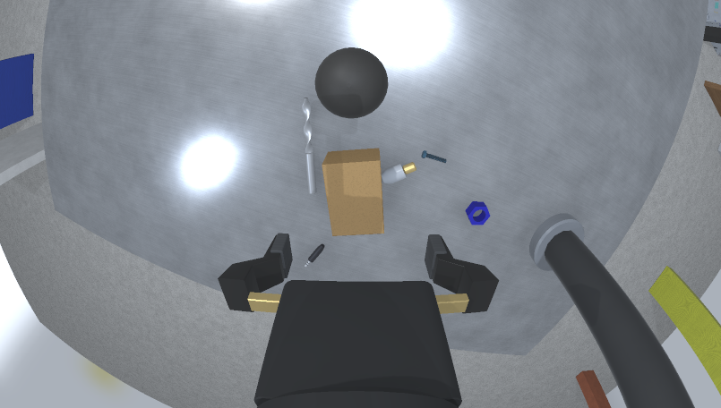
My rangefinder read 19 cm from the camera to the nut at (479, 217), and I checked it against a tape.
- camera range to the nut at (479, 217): 19 cm
